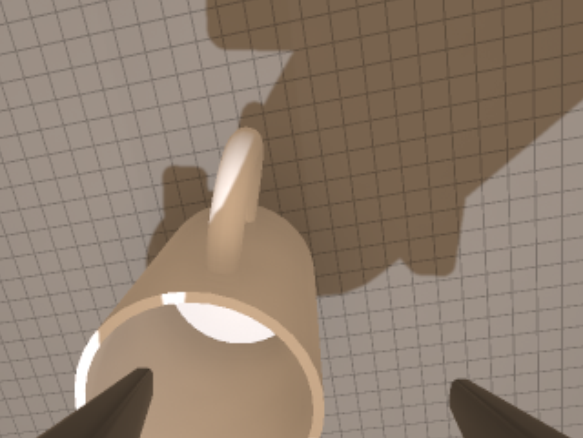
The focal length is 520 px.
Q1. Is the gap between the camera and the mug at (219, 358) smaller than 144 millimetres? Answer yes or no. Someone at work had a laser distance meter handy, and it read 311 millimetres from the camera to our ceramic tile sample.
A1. No

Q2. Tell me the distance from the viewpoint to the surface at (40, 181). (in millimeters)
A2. 225

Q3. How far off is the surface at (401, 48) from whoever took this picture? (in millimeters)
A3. 211

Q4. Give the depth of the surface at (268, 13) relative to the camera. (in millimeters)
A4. 208

